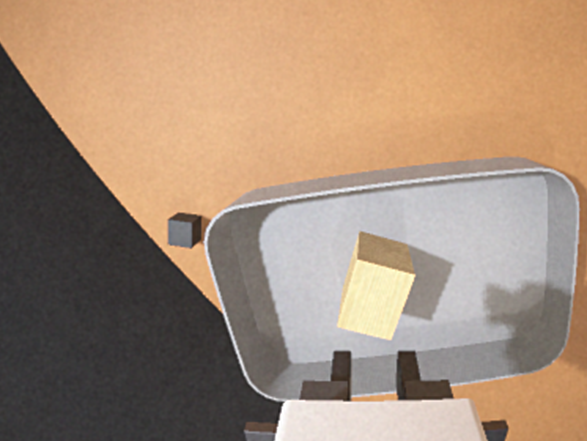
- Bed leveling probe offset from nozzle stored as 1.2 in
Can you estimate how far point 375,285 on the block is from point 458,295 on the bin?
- Just about 4.6 in.
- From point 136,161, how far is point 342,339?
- Roughly 10.9 in in a straight line.
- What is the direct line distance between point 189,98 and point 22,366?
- About 18.5 in.
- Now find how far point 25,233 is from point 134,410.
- They're about 15 in apart.
